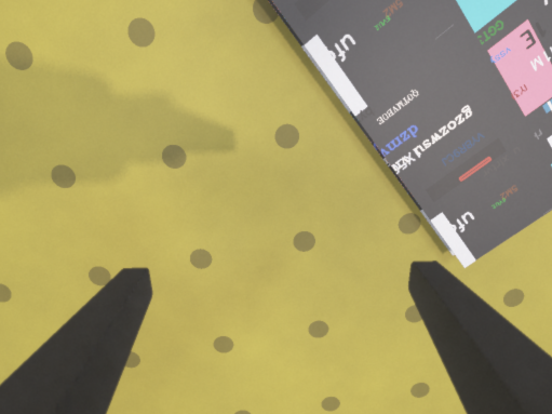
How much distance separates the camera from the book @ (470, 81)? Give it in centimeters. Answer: Close to 18 centimetres.
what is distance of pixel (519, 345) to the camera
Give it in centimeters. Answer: Pixel (519, 345) sits about 7 centimetres away.
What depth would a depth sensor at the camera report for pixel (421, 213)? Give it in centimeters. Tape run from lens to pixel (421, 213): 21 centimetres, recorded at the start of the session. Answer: It's 21 centimetres, as stated.
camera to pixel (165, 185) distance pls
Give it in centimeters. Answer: That's 20 centimetres.
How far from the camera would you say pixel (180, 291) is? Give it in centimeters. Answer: 22 centimetres from the camera.
